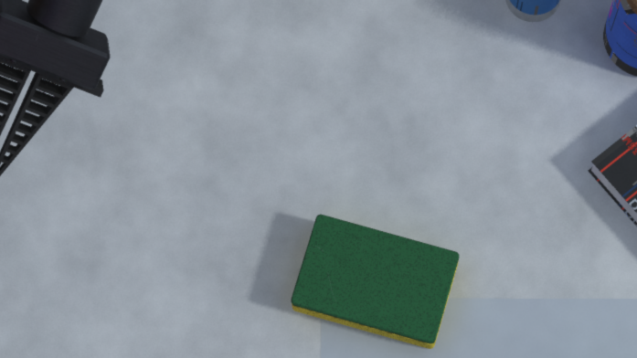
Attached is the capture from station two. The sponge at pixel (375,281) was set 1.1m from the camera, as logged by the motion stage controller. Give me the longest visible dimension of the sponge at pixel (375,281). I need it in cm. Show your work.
Depth ≈ 110.0 cm (as stated)
Edges: (302, 261), (446, 301)
Apparent span = √((446 - 302)² + (301 - 261)²) = 149 px
Focal length ≈ 1870 px
Actual span = depth × apparent span / focal length = 110.0 × 149 / 1870 = 8.8 cm
